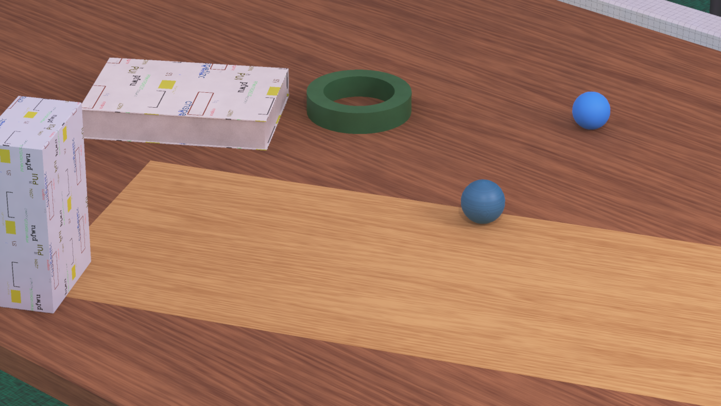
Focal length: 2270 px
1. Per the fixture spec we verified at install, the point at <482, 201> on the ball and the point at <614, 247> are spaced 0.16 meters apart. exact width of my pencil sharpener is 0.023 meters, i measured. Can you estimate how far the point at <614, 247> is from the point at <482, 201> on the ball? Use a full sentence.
Taking depth into account, the point at <482, 201> on the ball and the point at <614, 247> are 0.16 meters apart.
